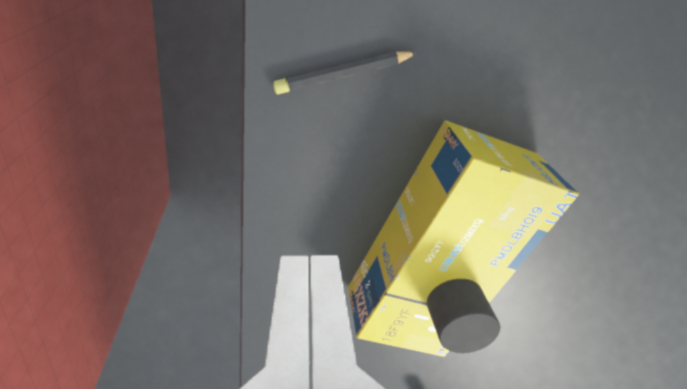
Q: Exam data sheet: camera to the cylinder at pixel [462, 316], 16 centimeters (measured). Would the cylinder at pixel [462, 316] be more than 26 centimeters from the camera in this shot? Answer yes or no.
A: No
